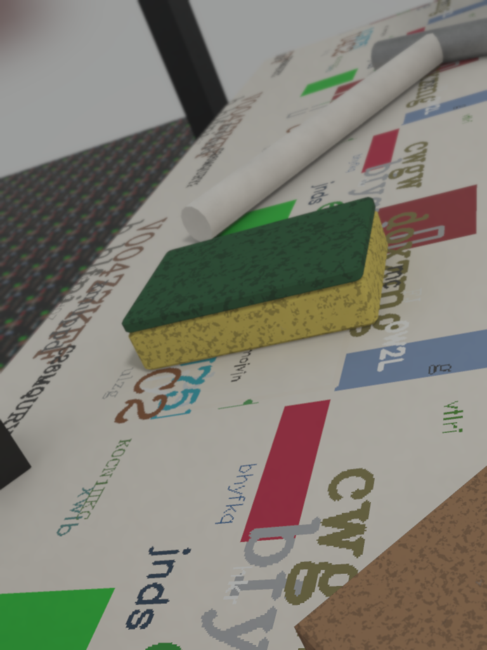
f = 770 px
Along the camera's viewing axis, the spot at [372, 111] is 54.9 cm out.
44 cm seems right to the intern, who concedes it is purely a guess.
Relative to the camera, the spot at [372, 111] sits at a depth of 54.9 cm.
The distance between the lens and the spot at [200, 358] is 34.3 cm.
